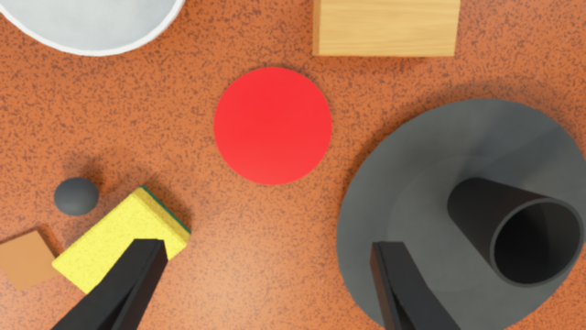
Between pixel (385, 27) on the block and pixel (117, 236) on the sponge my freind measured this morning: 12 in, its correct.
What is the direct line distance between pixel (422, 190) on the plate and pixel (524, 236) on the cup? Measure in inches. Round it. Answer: Approximately 4 in.
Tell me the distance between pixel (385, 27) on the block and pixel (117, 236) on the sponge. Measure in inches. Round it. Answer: 12 in.
